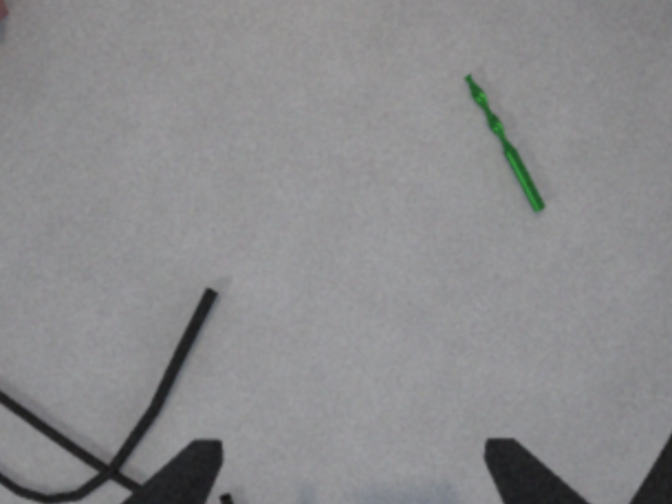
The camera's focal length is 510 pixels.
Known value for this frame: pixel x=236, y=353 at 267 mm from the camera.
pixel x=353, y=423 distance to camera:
271 mm
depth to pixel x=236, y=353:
267 mm
